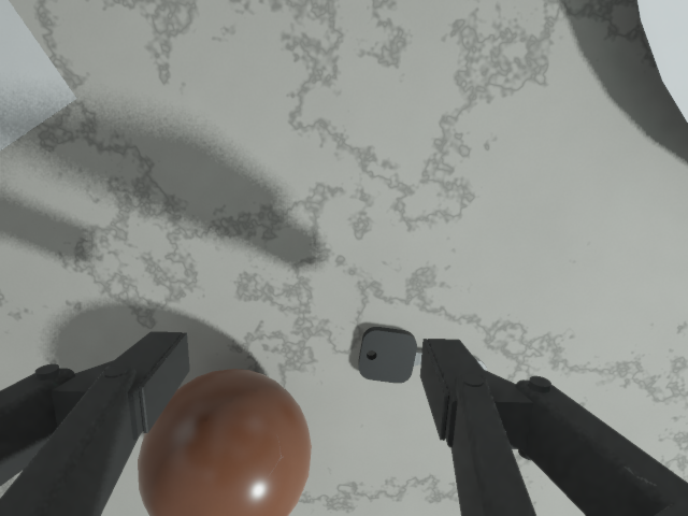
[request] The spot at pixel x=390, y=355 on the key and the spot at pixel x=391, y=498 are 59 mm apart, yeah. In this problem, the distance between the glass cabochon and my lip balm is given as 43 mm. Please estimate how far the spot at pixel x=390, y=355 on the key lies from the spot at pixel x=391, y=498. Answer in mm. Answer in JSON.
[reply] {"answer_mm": 59}
